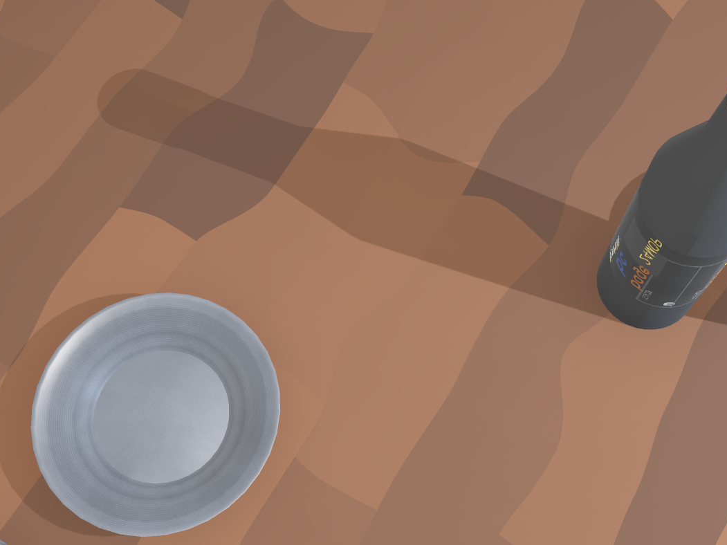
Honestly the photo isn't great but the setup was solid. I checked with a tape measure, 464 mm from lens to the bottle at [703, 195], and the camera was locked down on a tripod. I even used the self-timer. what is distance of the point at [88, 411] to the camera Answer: 595 mm
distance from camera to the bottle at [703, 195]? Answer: 464 mm
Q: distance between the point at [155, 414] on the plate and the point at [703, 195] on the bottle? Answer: 329 mm
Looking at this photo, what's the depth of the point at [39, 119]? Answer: 674 mm
